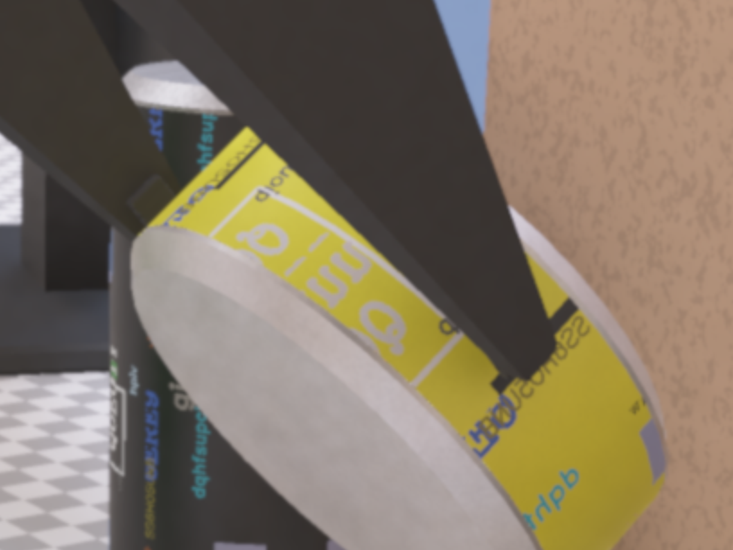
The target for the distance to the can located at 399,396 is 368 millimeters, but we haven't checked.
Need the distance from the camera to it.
287 millimeters

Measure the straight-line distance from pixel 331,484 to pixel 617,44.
146 millimeters

